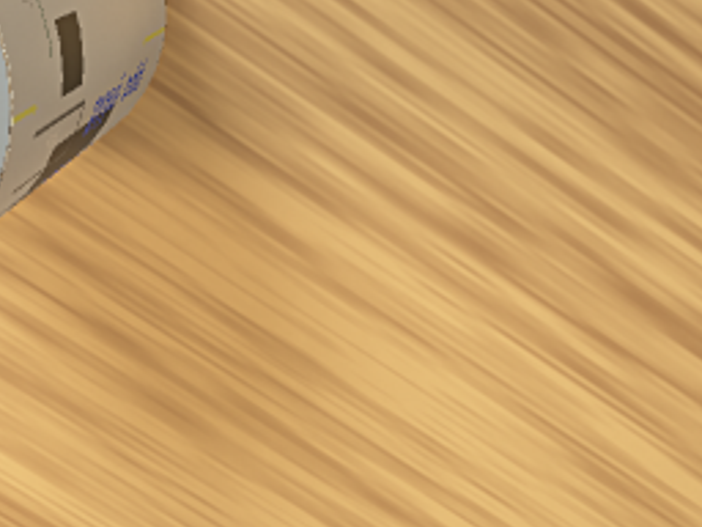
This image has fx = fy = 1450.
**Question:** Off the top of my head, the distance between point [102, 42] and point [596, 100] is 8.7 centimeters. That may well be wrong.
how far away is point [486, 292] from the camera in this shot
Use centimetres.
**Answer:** 33.6

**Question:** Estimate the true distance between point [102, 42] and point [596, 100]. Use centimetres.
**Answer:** 11.4

